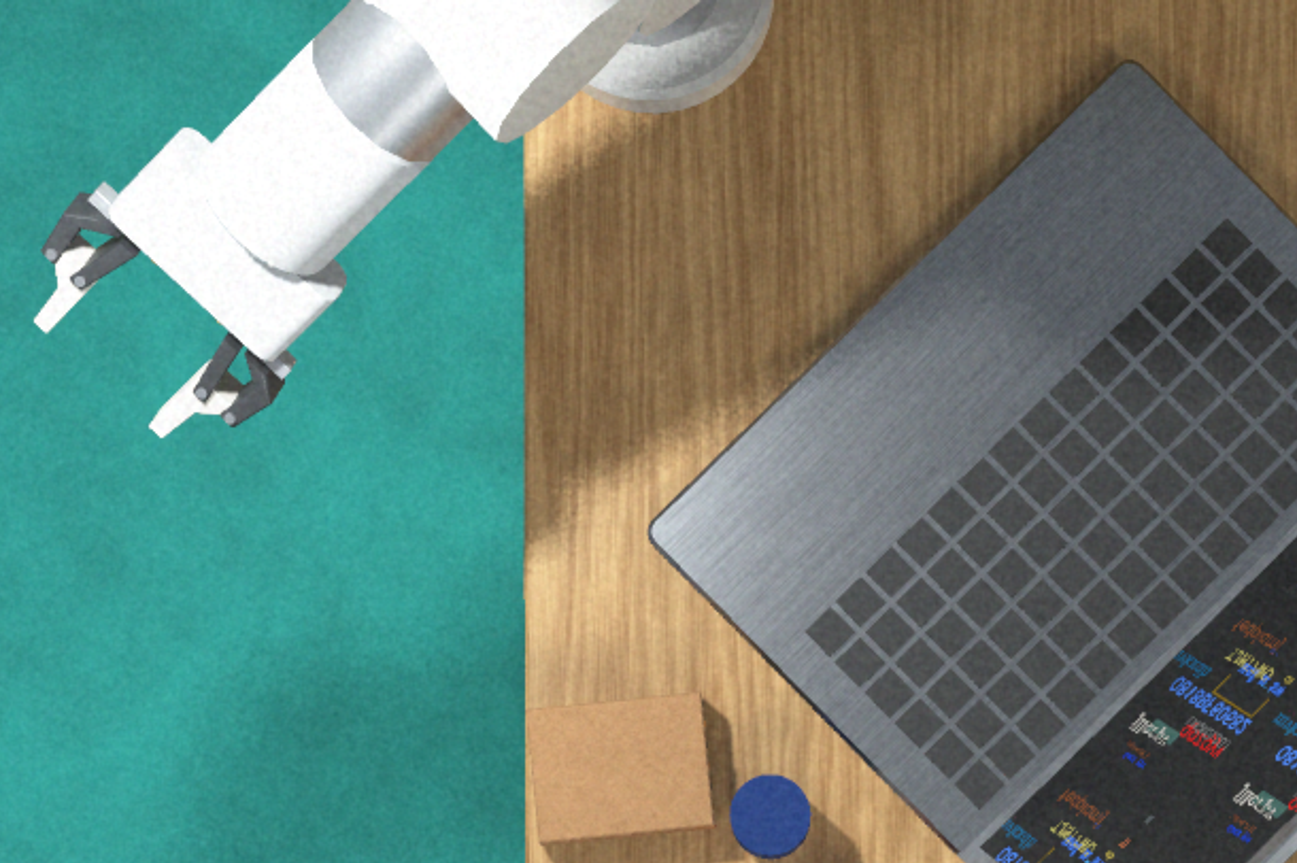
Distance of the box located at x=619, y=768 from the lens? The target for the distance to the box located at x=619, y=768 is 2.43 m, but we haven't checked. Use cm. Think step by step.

Physical size ≈ 7.8 cm
Edge pixels: (532, 778), (707, 760)
Size in the image = sqrt((707 - 532)^2 + (778 - 760)^2) = 176 px
Focal length ≈ 4460 px
Distance from the camera = focal length * physical size / size in the image = 4460 * 7.8 / 176 = 197.7 cm
